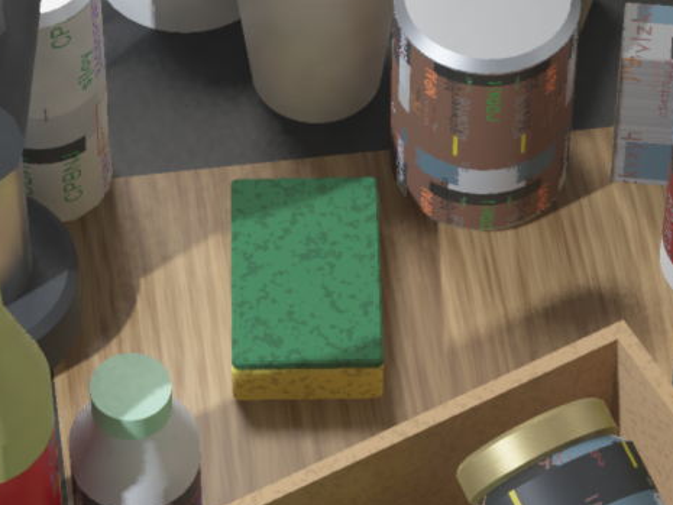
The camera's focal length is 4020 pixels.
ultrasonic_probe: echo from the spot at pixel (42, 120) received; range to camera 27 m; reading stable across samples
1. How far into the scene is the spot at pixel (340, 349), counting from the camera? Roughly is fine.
1.6 m.
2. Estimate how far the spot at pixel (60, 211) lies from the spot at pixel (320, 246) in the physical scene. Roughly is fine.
0.1 m.
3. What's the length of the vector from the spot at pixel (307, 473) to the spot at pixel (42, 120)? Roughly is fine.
0.2 m.
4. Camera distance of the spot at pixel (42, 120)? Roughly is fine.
That 27 m doesn't fit this picture. I'd estimate 1.6 m.
